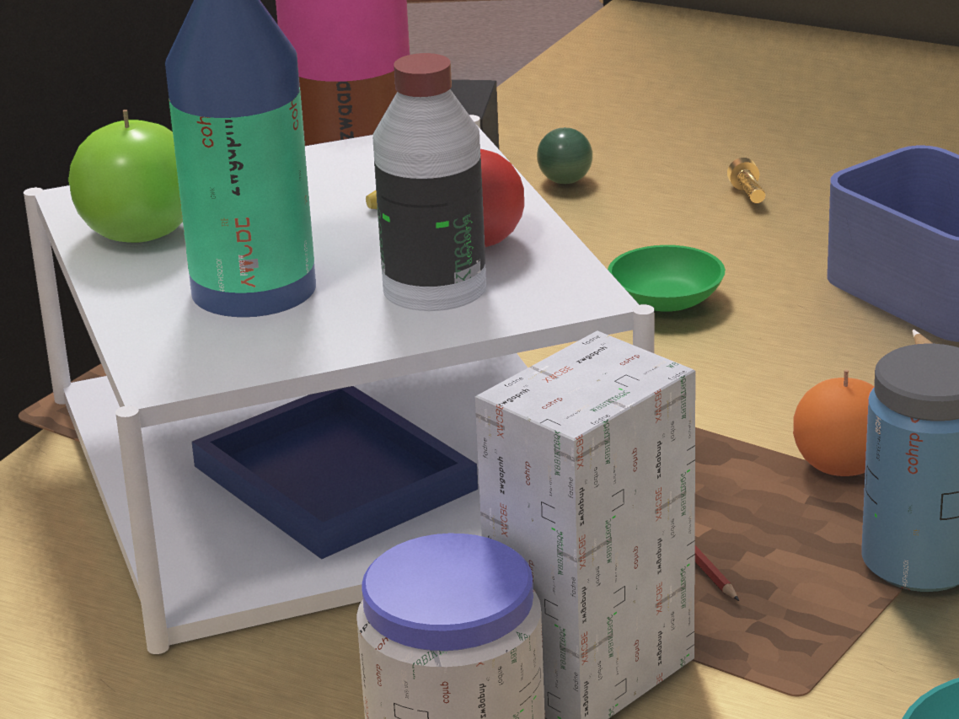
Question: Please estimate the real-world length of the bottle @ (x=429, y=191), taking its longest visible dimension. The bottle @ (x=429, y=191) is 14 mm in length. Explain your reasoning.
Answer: 14 mm can't be right, so I'll go by the picture.
Distance from the camera ≈ 123.5 cm
Opposite edges: (421, 53), (436, 310)
Span in the image = √((436 − 421)² + (310 − 53)²) = 257 px
Focal length ≈ 2300 px
Actual span = distance from the camera × span in the image / focal length = 123.5 × 257 / 2300 = 13.8 cm
